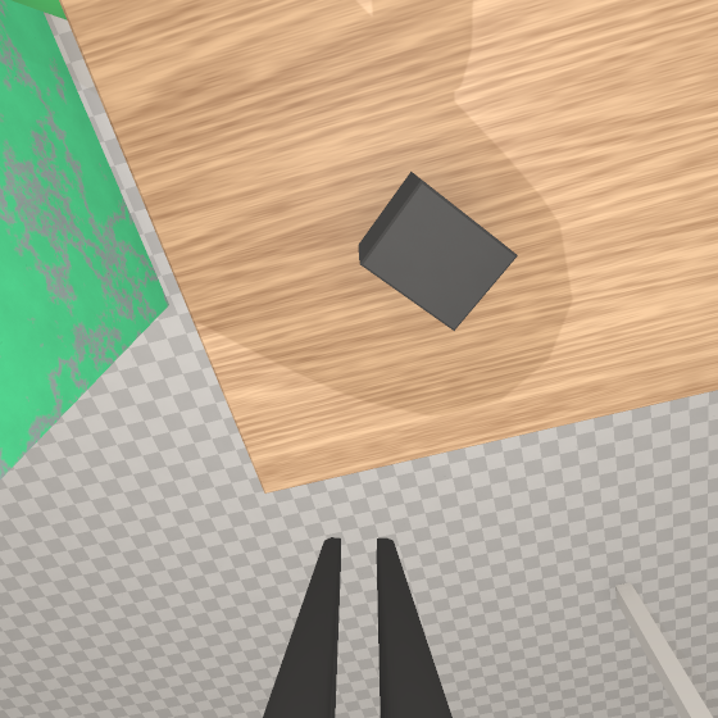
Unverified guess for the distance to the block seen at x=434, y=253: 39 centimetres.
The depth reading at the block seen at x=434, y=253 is 29.7 centimetres.
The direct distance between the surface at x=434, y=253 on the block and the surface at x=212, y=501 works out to 126.1 centimetres.
